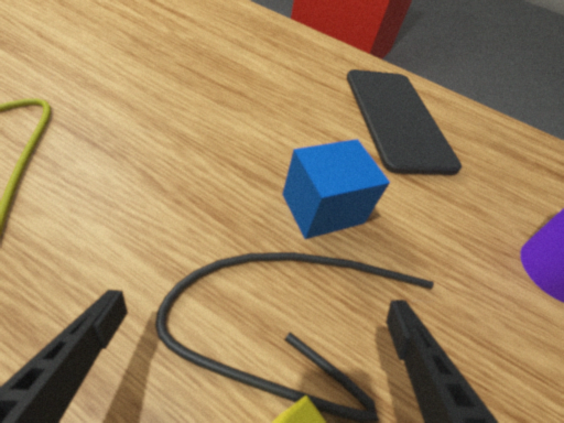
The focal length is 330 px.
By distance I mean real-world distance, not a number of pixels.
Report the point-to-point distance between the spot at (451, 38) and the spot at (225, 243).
Roughly 112.7 inches.
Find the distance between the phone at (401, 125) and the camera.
Roughly 11.3 inches.
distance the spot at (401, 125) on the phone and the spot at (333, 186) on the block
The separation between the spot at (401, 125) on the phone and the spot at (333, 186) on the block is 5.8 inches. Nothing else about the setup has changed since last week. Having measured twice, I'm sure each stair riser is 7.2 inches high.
5.8 inches.
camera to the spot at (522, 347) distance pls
Roughly 7.4 inches.
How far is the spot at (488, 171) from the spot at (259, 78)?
Roughly 8.8 inches.
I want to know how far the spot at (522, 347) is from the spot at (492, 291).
Roughly 1.3 inches.
